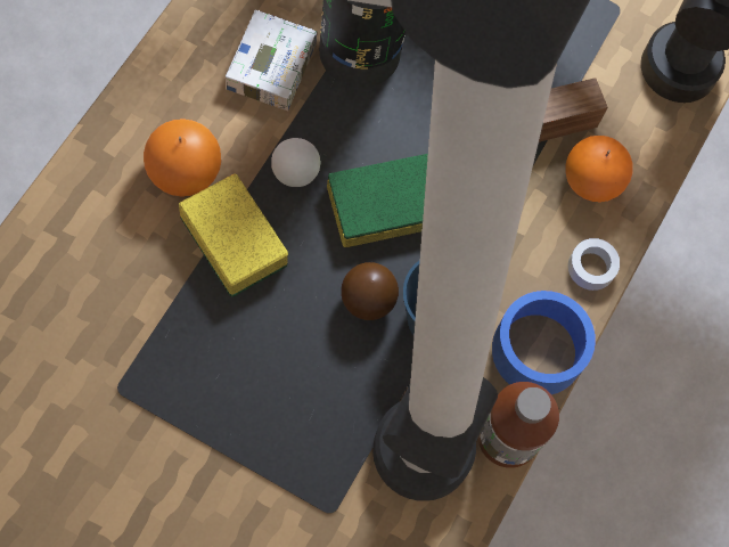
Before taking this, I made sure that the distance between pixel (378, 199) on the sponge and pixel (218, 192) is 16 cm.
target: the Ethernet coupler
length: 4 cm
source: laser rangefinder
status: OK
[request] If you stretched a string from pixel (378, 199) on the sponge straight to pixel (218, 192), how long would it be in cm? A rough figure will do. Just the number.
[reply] 16
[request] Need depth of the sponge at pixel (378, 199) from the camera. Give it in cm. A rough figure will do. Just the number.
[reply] 131
